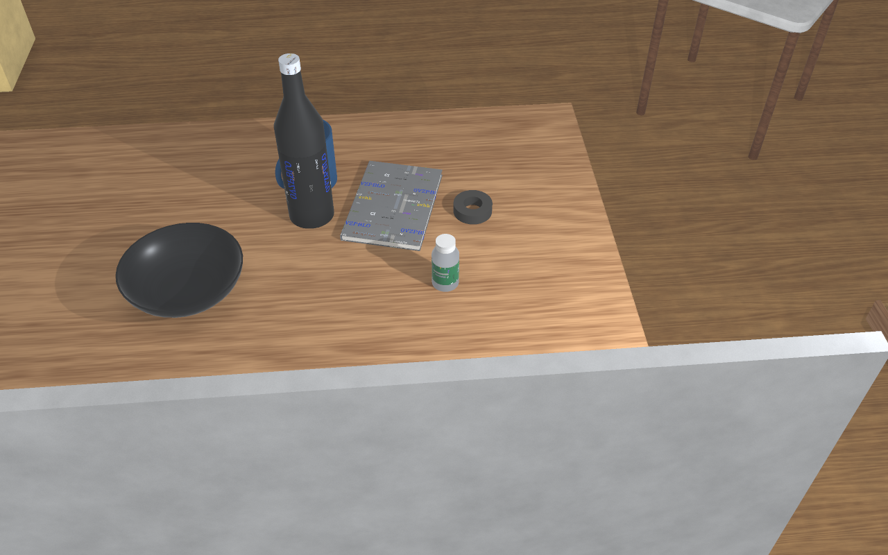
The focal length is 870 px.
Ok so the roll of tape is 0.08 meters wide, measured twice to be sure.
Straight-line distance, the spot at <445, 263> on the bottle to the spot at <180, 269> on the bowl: 0.52 meters.
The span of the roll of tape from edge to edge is 0.08 meters.
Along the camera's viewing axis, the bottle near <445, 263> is 1.6 meters out.
